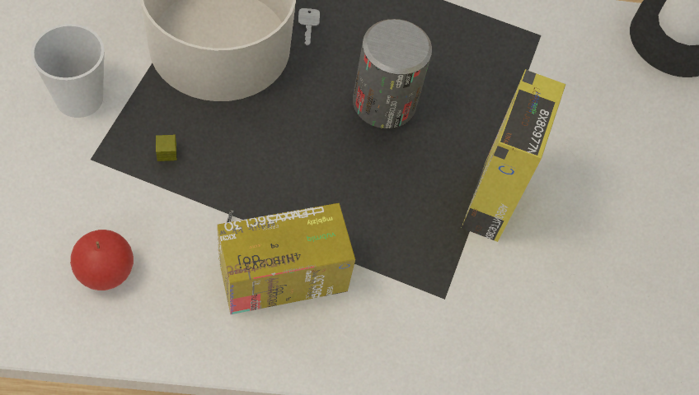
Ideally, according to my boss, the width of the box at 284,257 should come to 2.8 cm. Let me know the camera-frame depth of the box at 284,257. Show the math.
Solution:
Real span: about 12.5 cm
Opposite edges: (221, 269), (350, 245)
Span in the image = sqrt((350 - 221)^2 + (269 - 245)^2) = 131 px
Focal length: about 950 px
Distance = focal length * real span / span in the image = 950 * 12.5 / 131 = 90.6 cm
